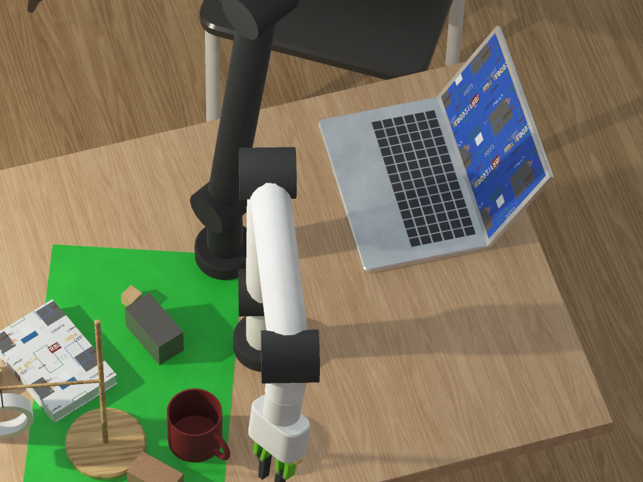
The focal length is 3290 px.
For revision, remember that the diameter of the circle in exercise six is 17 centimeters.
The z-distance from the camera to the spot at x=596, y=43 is 667 centimeters.
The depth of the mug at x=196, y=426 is 529 centimeters.
